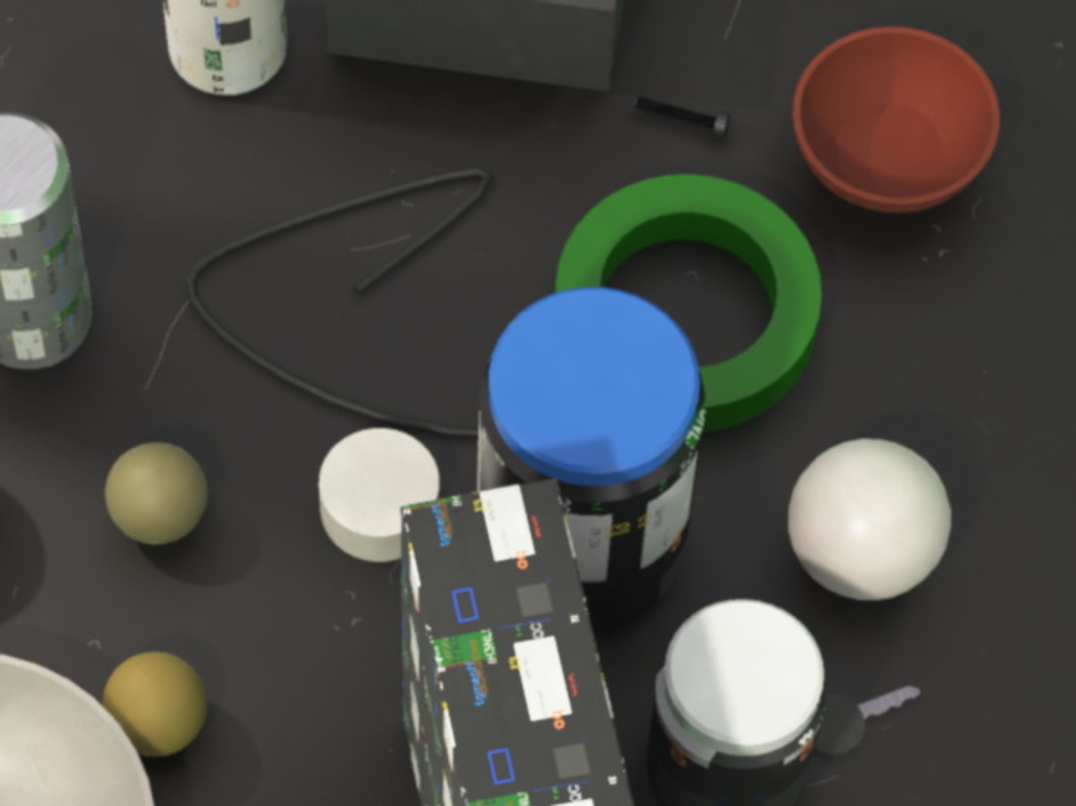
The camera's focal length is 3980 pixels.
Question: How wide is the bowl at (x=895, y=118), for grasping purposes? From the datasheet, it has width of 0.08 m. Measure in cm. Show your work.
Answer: True span ≈ 8.0 cm, as given
Answer: 8.0 cm
